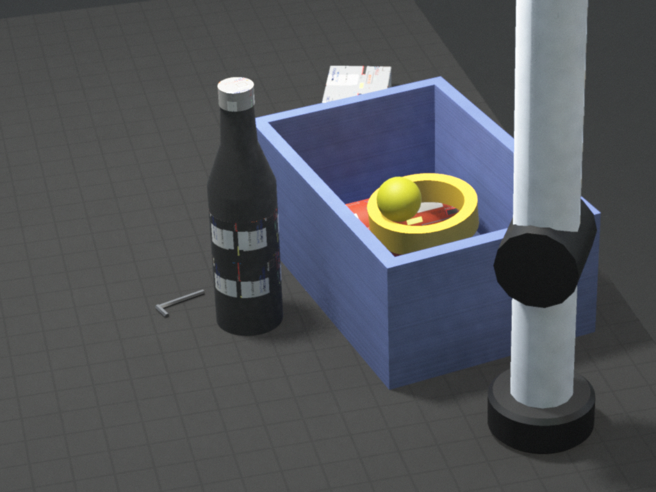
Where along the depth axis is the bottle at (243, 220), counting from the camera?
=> Looks like 166cm.
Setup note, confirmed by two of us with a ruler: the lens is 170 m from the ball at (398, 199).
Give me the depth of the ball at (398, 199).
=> 170 m can't be right. It looks like about 170cm.
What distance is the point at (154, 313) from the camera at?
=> It's about 176cm away.
